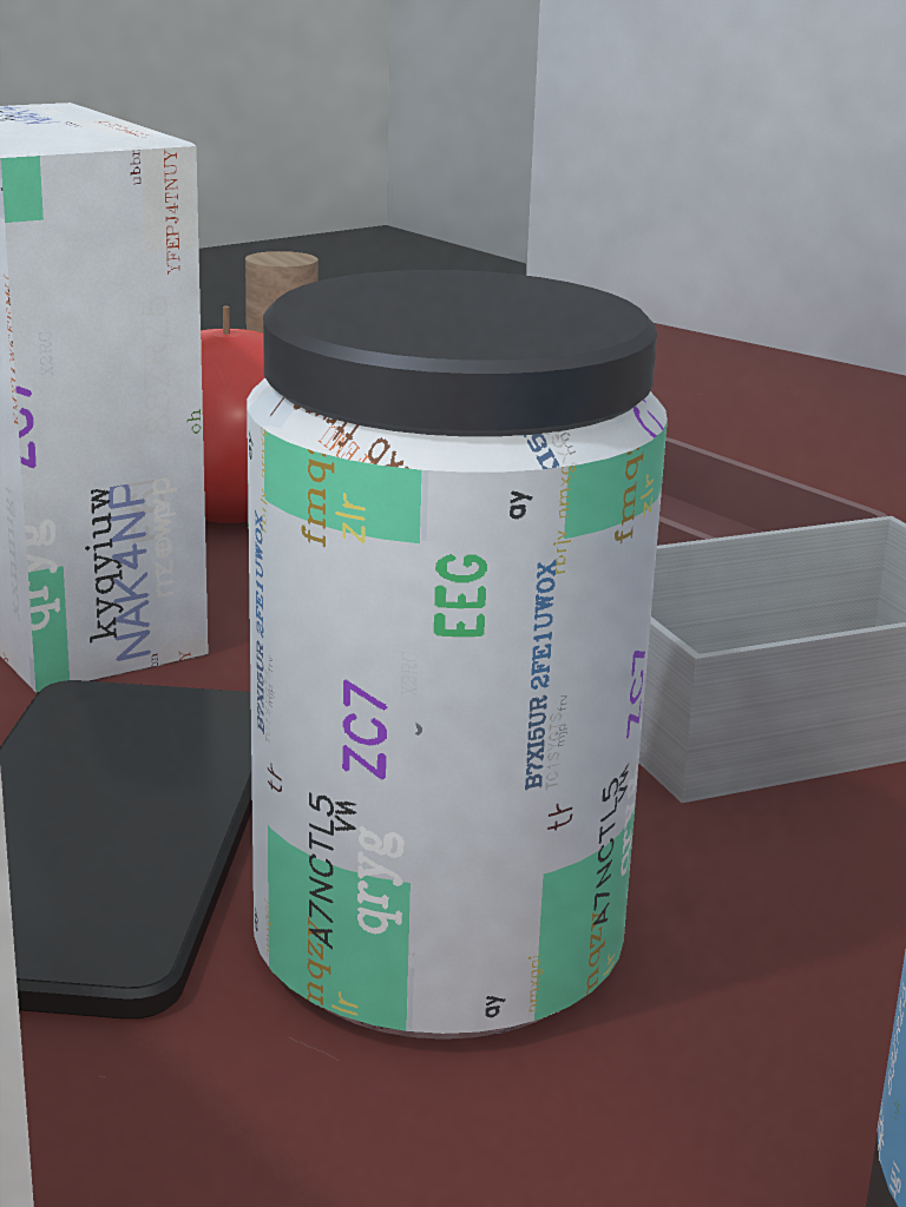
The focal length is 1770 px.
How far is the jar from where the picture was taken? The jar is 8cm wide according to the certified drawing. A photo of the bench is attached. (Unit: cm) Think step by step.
Actual span ≈ 8.0 cm (your figure)
Edges: (250, 654), (647, 654)
Span in pixels = 647 − 250 = 397 px
Depth = focal length × actual span ÷ span in pixels = 1770 × 8.0 ÷ 397 = 35.7 cm
